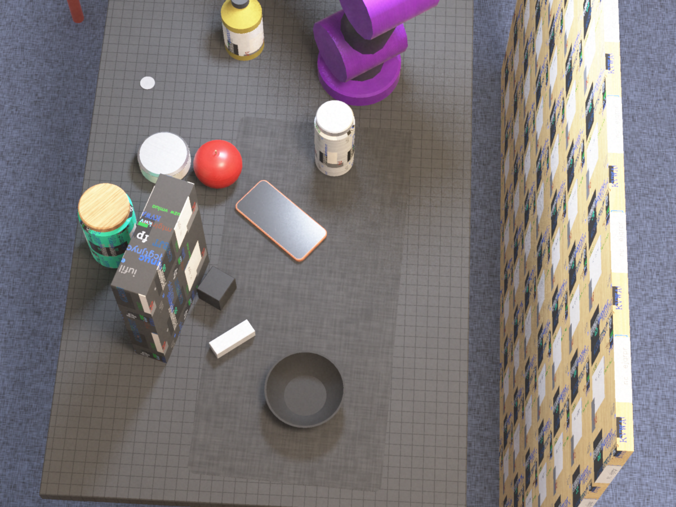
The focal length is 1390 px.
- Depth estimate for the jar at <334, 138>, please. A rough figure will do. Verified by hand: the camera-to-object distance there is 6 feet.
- 6 feet
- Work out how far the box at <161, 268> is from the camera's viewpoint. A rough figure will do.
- About 5 feet
